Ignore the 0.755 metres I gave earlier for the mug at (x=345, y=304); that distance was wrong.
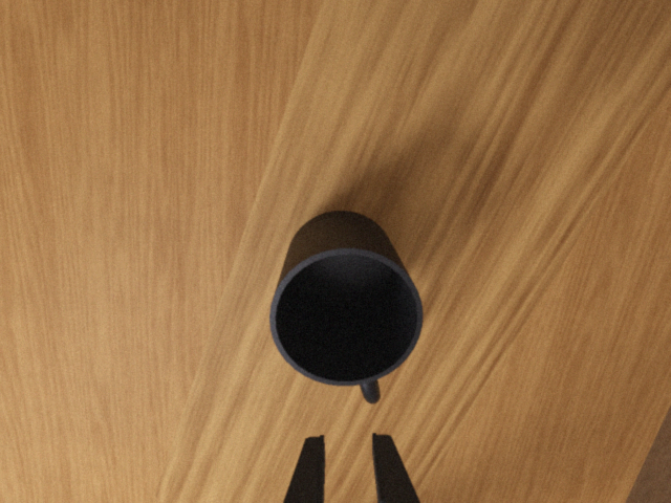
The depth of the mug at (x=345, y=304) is 0.286 metres.
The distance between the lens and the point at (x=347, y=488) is 0.346 metres.
